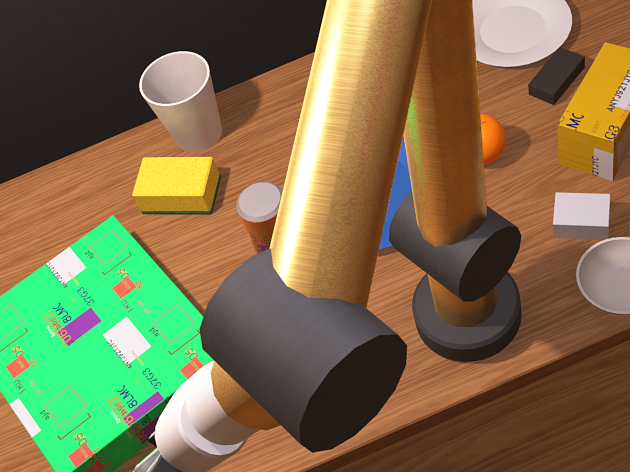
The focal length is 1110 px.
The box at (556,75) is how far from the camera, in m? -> It's roughly 1.341 m from the lens.
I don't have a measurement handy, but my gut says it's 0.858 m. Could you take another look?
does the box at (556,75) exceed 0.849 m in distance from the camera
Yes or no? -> Yes.
